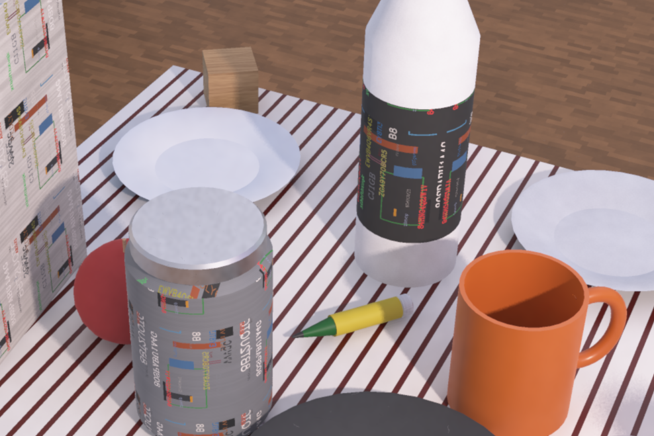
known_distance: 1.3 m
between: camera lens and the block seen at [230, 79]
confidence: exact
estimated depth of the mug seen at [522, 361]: 0.917 m
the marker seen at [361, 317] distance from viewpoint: 1.05 m
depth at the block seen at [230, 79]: 1.3 m
